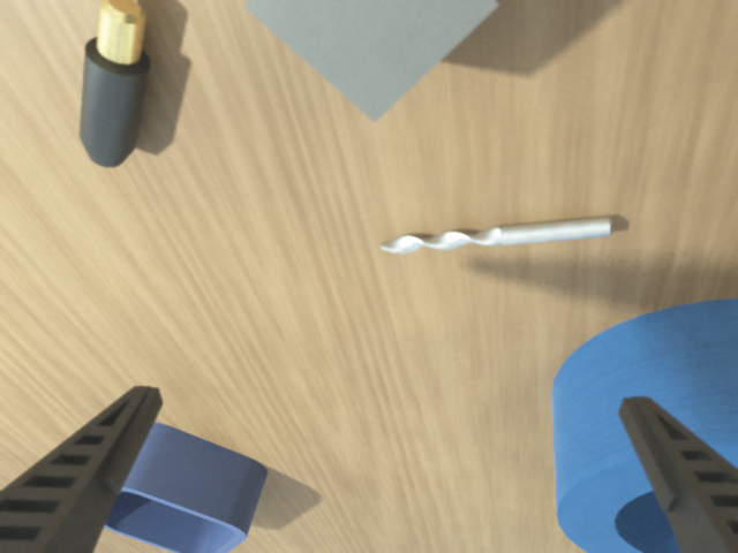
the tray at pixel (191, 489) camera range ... 300 mm.
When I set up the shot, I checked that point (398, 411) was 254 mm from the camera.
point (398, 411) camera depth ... 254 mm.
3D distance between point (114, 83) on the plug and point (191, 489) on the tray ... 239 mm.
